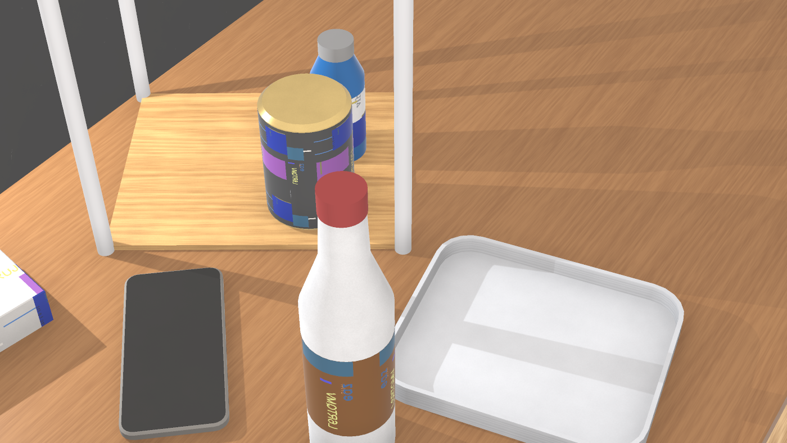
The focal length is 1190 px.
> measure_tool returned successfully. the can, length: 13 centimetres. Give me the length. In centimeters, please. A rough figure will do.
It's 13 centimetres long.
